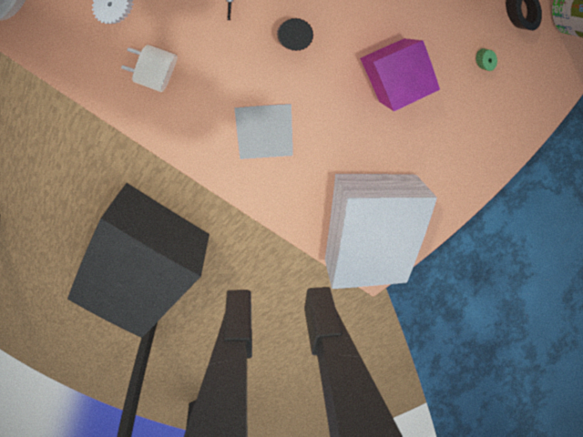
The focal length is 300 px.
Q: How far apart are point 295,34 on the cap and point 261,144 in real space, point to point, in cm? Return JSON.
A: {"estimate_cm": 12}
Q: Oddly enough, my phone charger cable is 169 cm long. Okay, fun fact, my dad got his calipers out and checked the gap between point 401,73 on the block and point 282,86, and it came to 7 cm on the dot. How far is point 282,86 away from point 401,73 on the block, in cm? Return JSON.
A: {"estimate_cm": 7}
